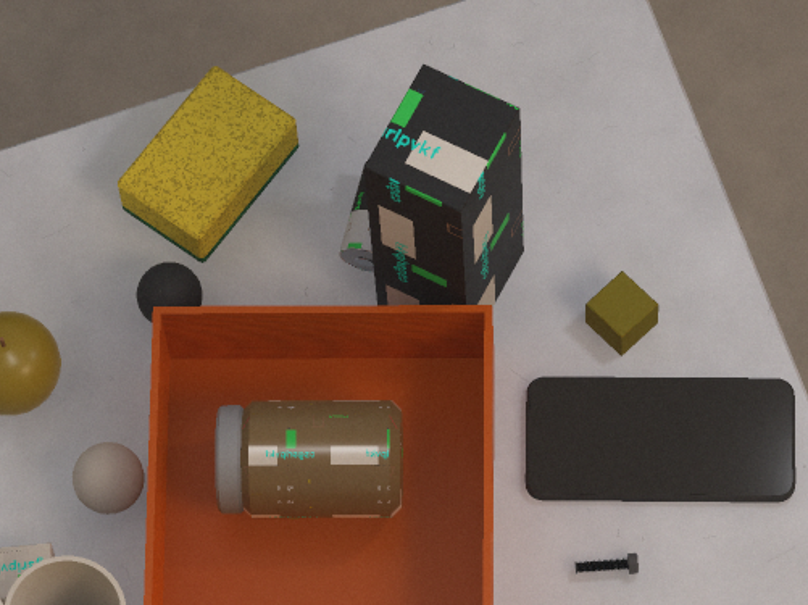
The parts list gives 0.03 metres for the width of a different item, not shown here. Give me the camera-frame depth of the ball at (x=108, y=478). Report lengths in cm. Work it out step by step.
Physical size ≈ 4.2 cm
Opposite edges: (73, 478), (144, 478)
Size in pixels = 144 - 73 = 71 px
Focal length ≈ 4790 px
Depth = focal length · physical size / size in pixels = 4790 · 4.2 / 71 = 283.4 cm
